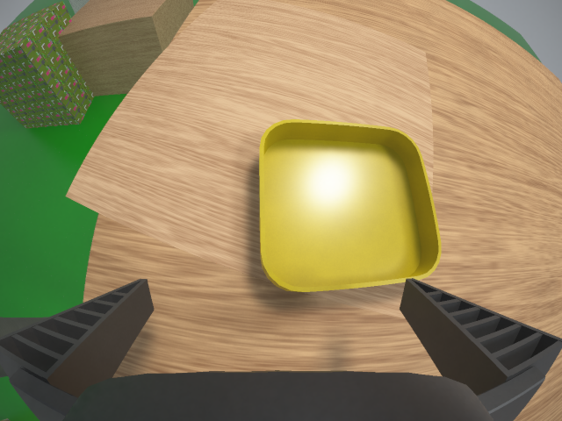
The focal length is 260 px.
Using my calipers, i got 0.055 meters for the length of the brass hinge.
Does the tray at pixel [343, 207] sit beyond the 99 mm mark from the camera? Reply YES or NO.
YES

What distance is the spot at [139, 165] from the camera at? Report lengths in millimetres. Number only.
151

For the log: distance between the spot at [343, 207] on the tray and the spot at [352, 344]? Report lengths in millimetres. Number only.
81

